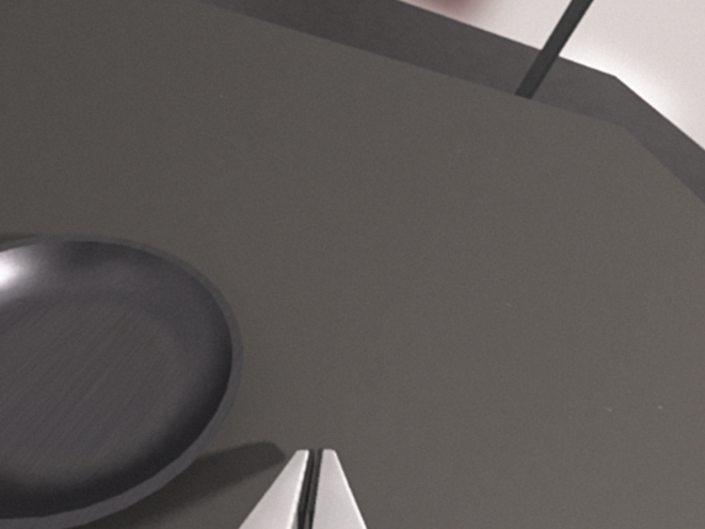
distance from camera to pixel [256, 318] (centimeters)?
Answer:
15.9 centimeters.
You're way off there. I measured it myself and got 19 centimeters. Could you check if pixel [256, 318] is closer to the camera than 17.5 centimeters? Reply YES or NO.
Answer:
NO.
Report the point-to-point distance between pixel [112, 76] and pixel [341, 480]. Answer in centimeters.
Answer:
26.8 centimeters.
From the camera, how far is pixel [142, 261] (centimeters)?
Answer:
17.2 centimeters.
